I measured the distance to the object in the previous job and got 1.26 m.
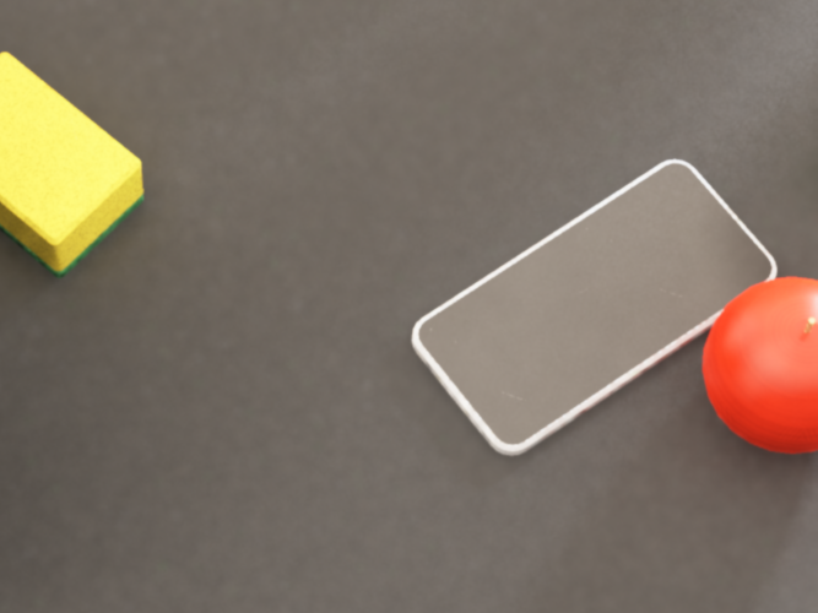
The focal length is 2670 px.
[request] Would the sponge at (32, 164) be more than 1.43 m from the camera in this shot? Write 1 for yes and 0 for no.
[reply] 0
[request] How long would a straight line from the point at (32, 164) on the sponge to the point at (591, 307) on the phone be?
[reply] 0.26 m
